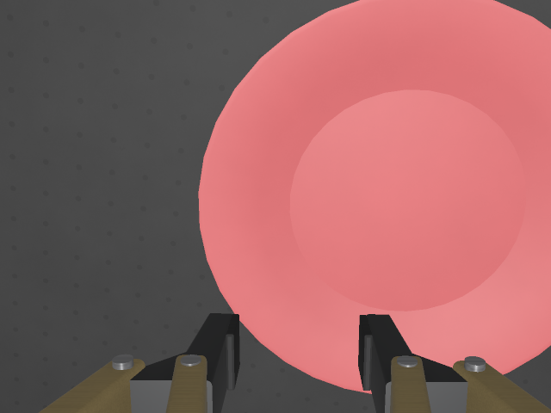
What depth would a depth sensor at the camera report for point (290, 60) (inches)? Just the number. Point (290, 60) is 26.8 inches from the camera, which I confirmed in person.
26.8

